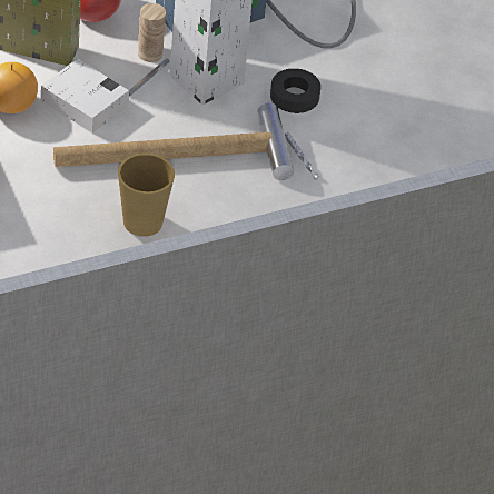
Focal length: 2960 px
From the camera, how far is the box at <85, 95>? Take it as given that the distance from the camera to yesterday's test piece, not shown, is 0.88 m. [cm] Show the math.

True span ~ 9.5 cm
Opposite edges: (53, 75), (115, 115)
Span in the image = sqrt((115 - 53)**2 + (115 - 75)**2) = 74 px
Distance from the camera = focal length * true span / span in the image = 2960 * 9.5 / 74 = 380.0 cm
